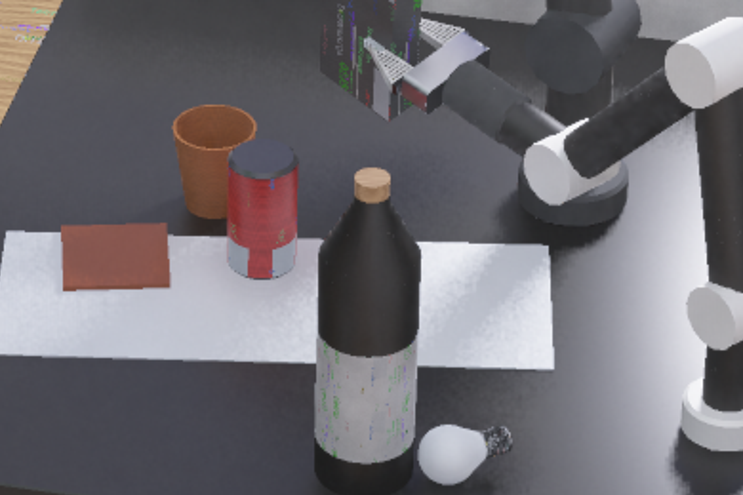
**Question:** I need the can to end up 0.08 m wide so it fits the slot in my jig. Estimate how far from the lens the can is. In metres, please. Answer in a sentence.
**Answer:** The depth of the can is 3.6 m.

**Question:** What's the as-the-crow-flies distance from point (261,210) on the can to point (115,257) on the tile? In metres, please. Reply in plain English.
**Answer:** Straight-line distance, point (261,210) on the can to point (115,257) on the tile: 0.16 m.

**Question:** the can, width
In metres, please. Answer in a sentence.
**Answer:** The can measures 0.06 m across.

